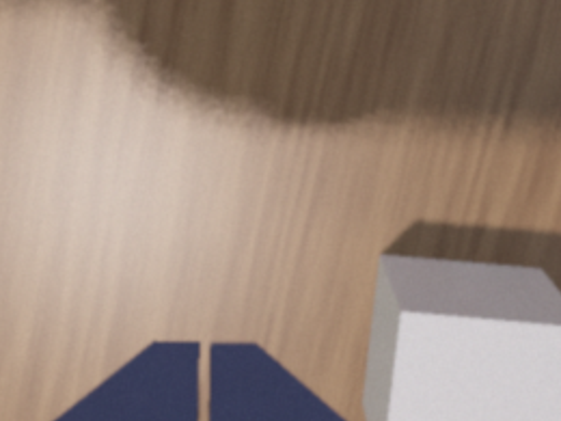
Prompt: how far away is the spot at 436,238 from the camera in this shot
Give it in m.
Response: It's 0.219 m away.

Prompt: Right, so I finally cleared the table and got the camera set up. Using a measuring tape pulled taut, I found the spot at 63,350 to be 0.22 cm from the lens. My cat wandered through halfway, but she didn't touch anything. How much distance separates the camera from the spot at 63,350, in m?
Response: 0.22 cm can't be right. It looks like about 0.223 m.

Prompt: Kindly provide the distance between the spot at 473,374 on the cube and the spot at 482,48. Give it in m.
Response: About 0.06 m, straight-line.

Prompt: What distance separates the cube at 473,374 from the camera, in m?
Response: Its depth is about 0.193 m.

